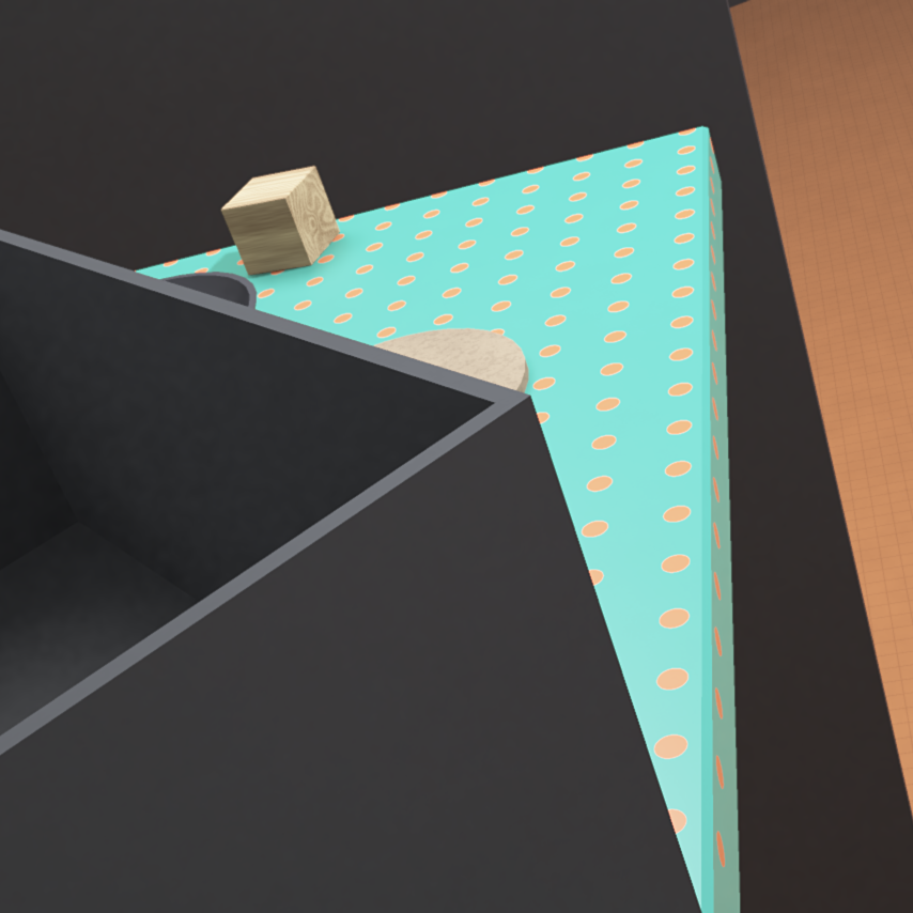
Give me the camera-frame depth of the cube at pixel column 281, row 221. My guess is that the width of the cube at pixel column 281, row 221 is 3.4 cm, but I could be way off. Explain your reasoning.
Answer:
Physical size ≈ 4.6 cm
Edge pixels: (234, 240), (328, 204)
Apparent size = √((328 - 234)² + (240 - 204)²) = 101 px
Focal length ≈ 1520 px
Distance = focal length × physical size / apparent size = 1520 × 4.6 / 101 = 69.2 cm
